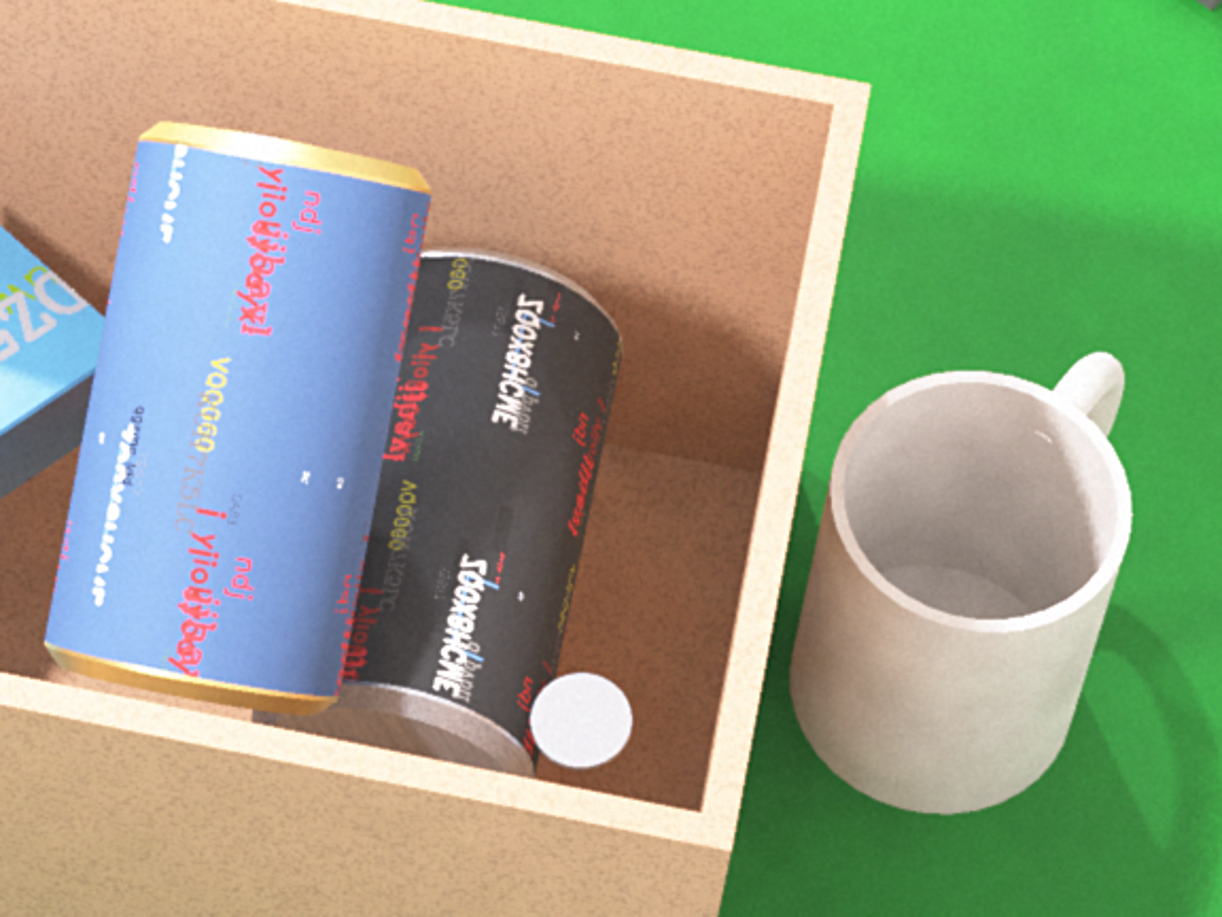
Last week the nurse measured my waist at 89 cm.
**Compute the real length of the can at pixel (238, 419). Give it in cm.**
Roughly 12.1 cm.

